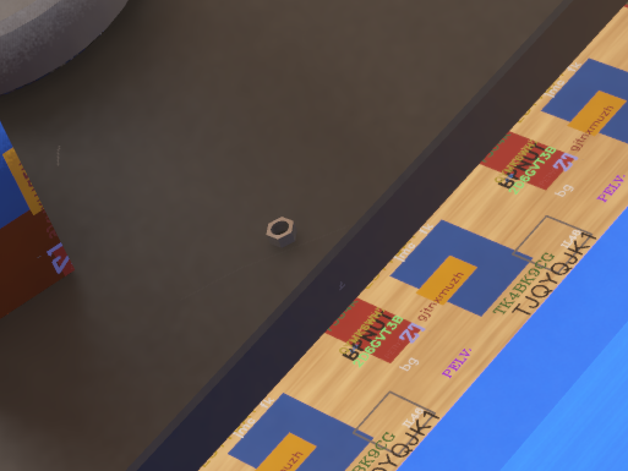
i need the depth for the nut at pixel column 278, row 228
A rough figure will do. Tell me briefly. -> Close to 100 cm.
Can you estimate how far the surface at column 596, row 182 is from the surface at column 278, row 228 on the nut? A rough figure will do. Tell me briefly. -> Somewhere around 101 cm.
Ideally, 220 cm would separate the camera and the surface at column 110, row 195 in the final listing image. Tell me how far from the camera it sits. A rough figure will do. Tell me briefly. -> Looks like 104 cm.
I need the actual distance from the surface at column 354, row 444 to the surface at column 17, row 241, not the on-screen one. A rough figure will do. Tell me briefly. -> It comes to 91 cm.
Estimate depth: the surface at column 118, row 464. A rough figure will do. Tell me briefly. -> Roughly 95 cm from the viewpoint.
